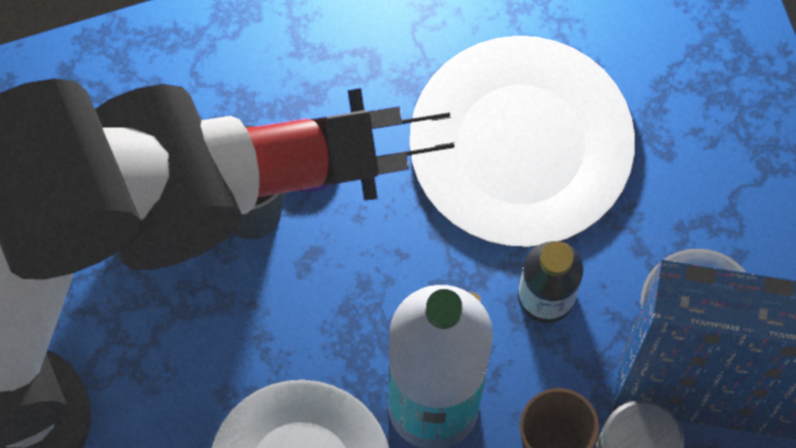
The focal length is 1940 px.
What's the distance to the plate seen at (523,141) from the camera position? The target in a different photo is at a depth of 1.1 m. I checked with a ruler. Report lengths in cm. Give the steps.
Real size ≈ 22.1 cm
Edges: (410, 140), (633, 140)
Size in pixels = 633 - 410 = 223 px
Distance from the camera = focal length * real size / size in pixels = 1940 * 22.1 / 223 = 192.3 cm
